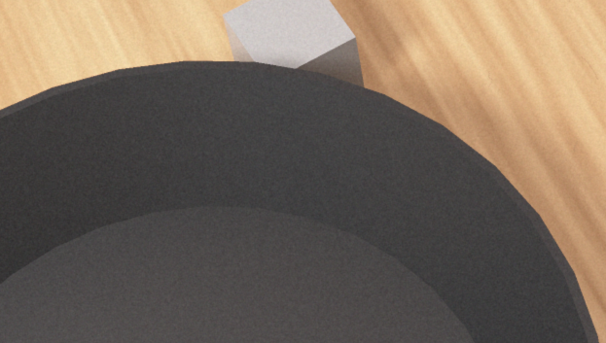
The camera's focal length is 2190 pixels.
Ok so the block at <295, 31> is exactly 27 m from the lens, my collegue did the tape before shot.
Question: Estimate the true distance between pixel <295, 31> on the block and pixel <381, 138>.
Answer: I get 2 in.

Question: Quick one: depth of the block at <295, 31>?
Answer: 27 m can't be right. It looks like about 26.8 in.

